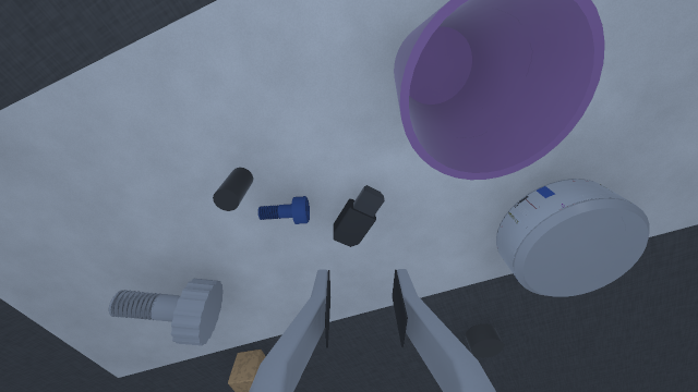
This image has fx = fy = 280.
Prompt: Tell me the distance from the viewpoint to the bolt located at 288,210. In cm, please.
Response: 19.2 cm or so.

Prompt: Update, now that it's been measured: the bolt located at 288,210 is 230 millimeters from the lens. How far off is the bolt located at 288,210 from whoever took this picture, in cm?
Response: From what you told me, 23 cm.

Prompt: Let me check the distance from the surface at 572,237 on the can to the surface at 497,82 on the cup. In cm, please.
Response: Straight line: 13.8 cm.

